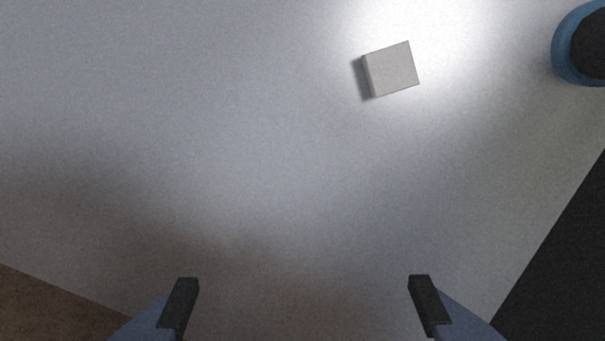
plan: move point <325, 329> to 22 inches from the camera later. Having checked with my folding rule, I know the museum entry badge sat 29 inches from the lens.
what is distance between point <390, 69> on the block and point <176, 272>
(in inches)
Approx. 15.1 inches
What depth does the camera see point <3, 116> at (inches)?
Approx. 19.4 inches
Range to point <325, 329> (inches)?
Approx. 21 inches
